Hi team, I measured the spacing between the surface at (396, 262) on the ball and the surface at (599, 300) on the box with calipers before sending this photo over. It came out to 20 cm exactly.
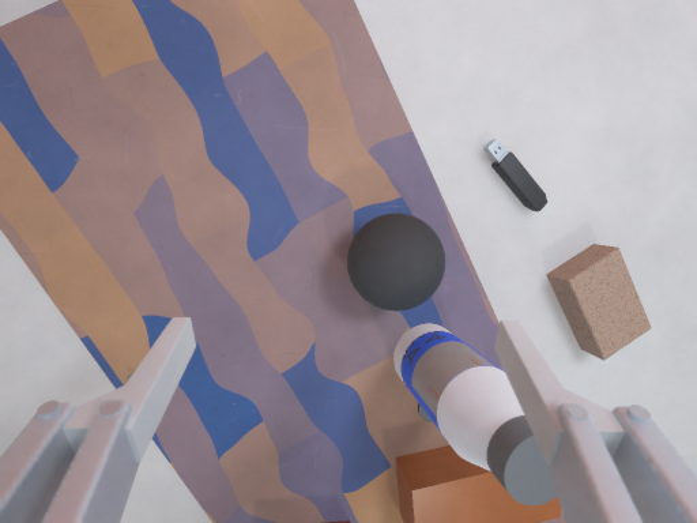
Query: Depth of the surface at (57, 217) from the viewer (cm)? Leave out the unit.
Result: 29.5
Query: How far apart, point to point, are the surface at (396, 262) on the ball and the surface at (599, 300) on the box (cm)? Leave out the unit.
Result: 20
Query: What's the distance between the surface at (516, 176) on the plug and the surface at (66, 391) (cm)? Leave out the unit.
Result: 38.3
